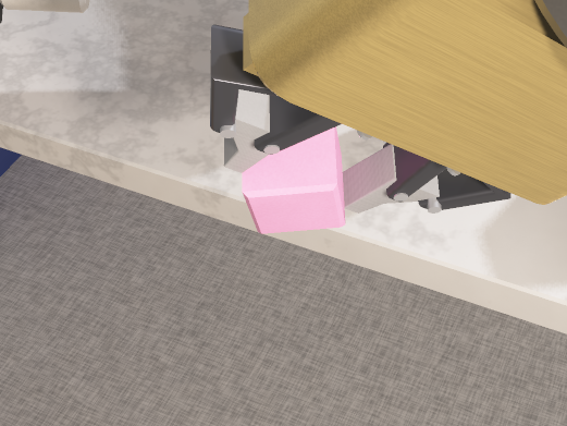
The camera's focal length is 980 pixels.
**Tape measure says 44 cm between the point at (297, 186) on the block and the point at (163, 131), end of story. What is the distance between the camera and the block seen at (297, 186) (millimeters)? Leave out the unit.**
288

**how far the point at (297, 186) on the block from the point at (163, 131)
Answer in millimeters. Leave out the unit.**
440

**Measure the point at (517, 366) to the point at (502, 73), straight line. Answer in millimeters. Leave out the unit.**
1501

